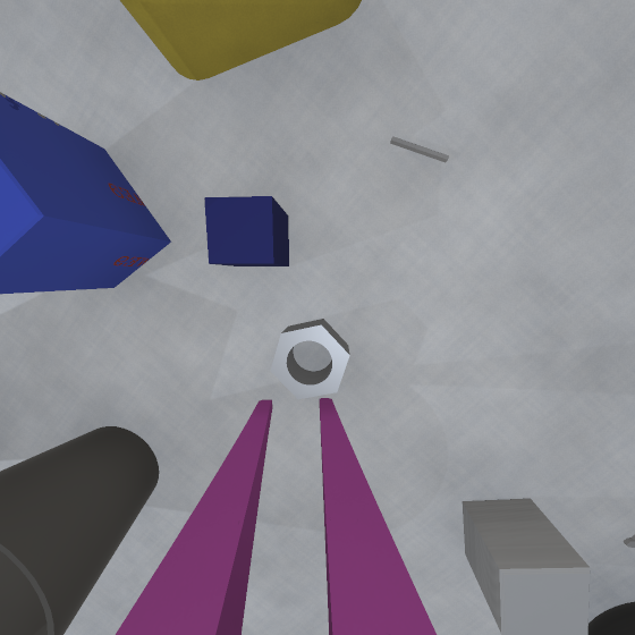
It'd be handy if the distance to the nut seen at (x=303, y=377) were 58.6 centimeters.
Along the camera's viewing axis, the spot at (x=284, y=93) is 13.4 centimeters out.
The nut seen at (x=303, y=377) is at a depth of 14.7 centimeters.
